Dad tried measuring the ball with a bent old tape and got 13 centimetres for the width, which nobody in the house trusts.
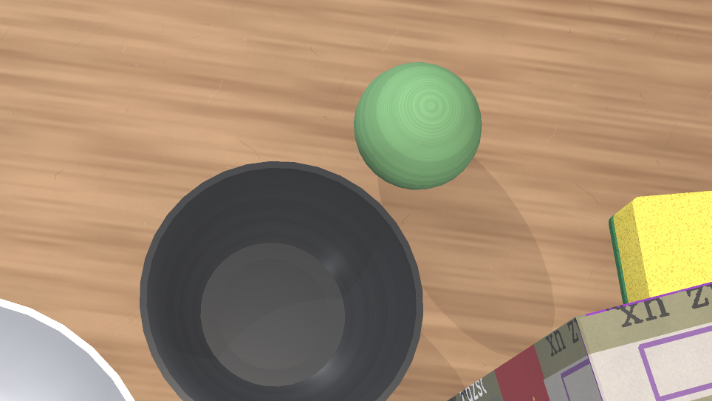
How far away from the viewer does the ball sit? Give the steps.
Real span ≈ 5.5 cm
Endpoints: (354, 126), (481, 126)
Apparent span = 481 - 354 = 127 px
Focal length ≈ 1630 px
Depth = focal length × real span / apparent span = 1630 × 5.5 / 127 = 70.6 cm
